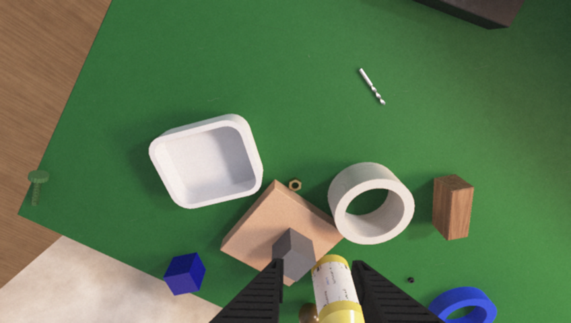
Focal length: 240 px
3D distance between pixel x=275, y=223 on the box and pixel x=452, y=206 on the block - 9.2 inches
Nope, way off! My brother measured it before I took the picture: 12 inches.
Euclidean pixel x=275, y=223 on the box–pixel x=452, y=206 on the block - 12 inches
